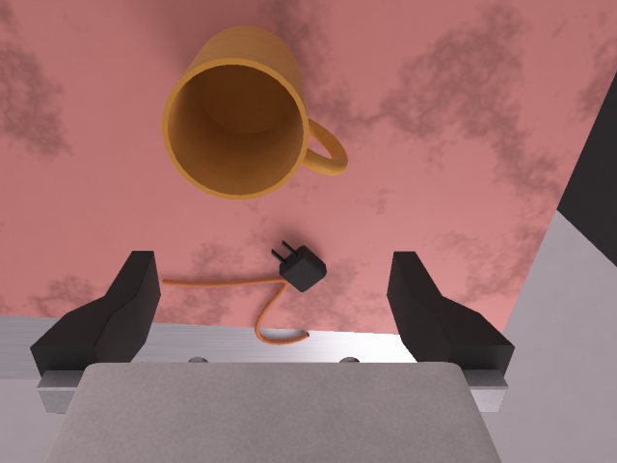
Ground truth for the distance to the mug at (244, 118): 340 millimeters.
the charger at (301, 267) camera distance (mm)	394
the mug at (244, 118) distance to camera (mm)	340
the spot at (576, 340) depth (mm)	1835
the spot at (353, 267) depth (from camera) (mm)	423
